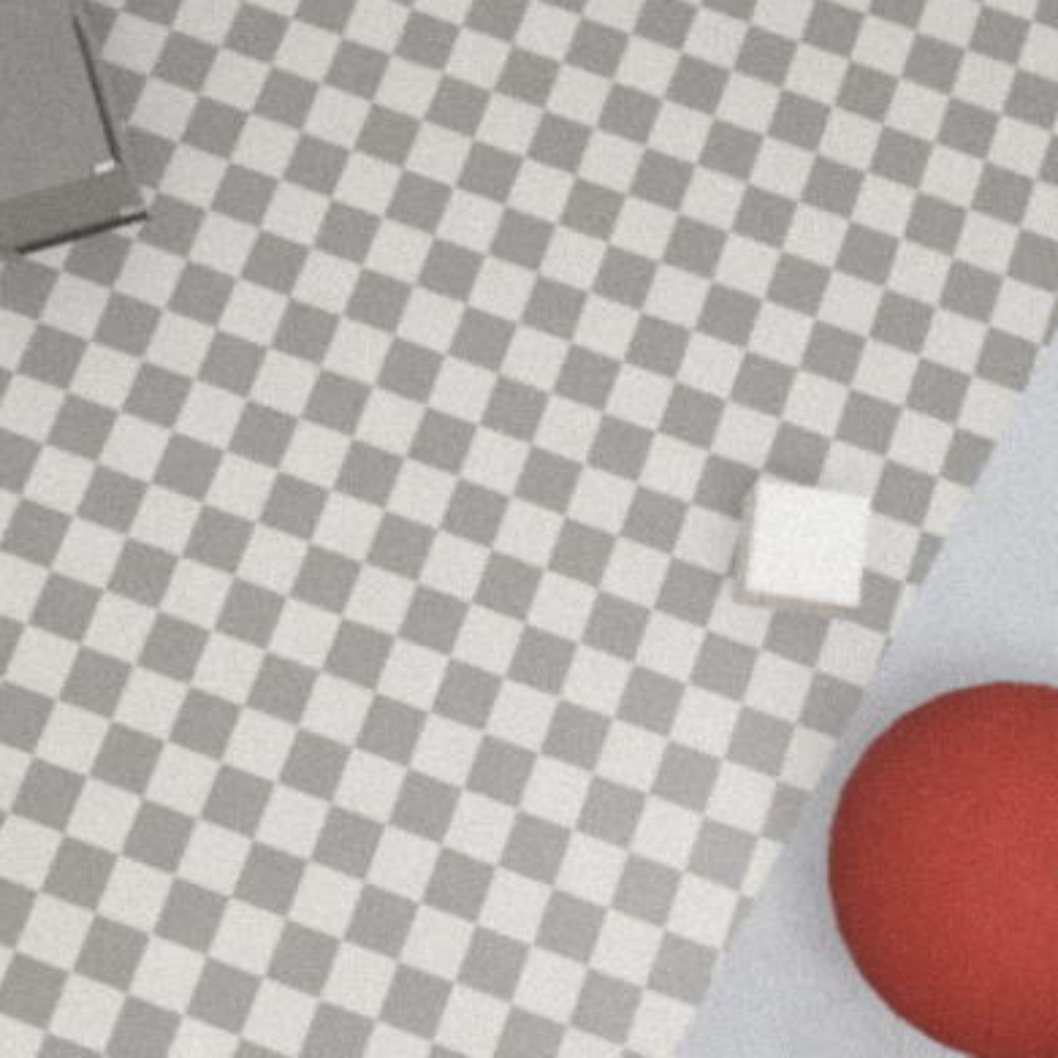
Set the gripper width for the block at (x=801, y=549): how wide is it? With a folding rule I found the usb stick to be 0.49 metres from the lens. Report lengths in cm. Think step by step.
Depth ≈ 41.0 cm
Edge pixels: (742, 541), (863, 557)
Apparent size = √((863 − 742)² + (557 − 541)²) = 122 px
Focal length ≈ 1860 px
Actual size = depth × apparent size / focal length = 41.0 × 122 / 1860 = 2.7 cm
